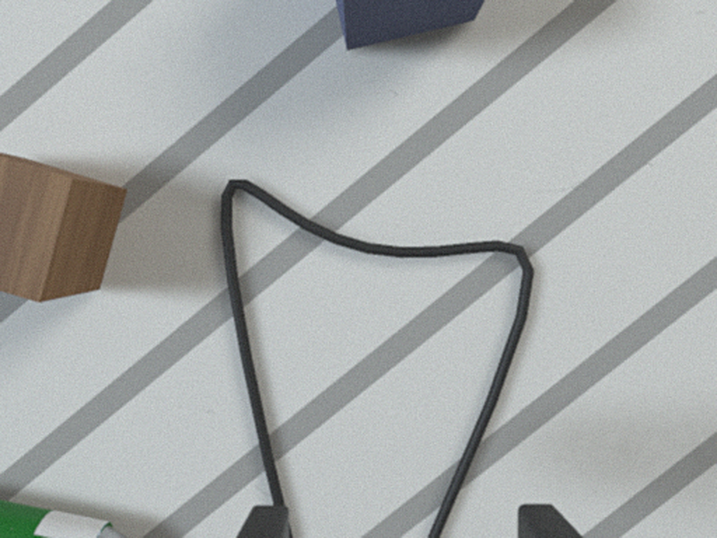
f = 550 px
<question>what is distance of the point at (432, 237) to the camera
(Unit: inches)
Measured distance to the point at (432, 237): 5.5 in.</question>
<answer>It's 5.5 in.</answer>
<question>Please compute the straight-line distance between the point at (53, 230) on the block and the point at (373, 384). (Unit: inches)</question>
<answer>It comes to 3.2 in.</answer>
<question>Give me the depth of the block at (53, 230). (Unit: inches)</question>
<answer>That's 4.5 in.</answer>
